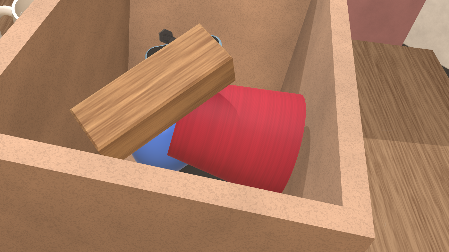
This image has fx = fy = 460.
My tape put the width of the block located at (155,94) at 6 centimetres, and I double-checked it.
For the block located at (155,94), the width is 6 centimetres.
